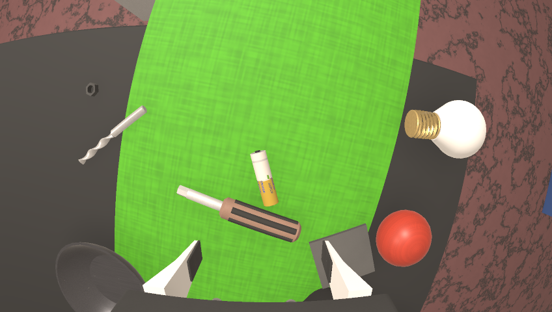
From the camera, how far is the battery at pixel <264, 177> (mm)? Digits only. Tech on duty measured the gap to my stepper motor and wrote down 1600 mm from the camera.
236
